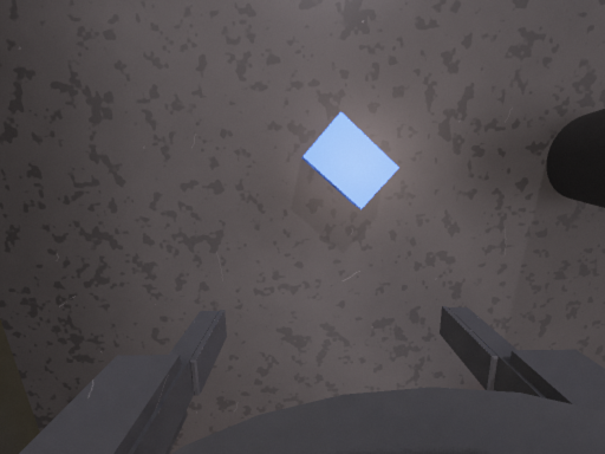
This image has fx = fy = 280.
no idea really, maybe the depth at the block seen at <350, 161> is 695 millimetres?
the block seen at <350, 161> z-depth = 177 millimetres
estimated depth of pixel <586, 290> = 233 millimetres
